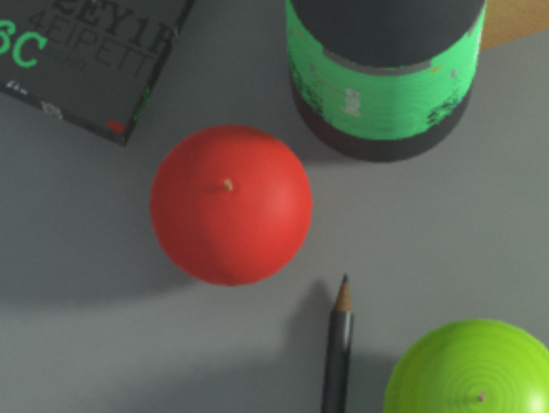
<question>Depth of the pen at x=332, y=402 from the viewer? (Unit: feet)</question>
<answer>4.5 feet</answer>
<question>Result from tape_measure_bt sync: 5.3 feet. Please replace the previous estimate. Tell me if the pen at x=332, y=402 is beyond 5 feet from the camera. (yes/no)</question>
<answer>yes</answer>
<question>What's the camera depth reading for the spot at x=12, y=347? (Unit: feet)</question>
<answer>5.4 feet</answer>
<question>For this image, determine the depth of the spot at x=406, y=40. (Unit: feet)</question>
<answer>4.7 feet</answer>
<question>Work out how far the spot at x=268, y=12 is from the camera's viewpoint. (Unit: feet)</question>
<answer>5.5 feet</answer>
